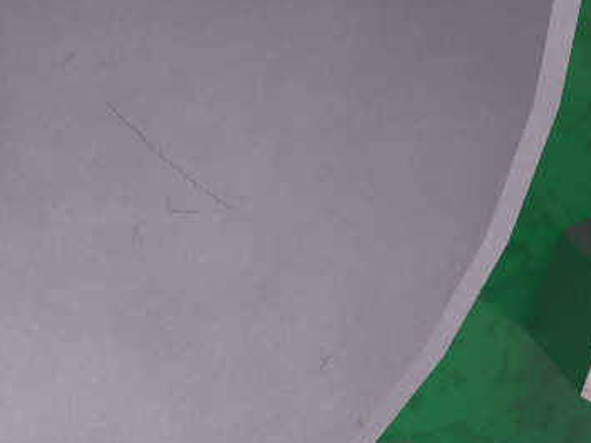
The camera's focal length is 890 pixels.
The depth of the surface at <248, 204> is 126mm.
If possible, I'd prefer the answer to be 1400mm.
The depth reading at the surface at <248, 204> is 126mm.
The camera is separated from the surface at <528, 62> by 97mm.
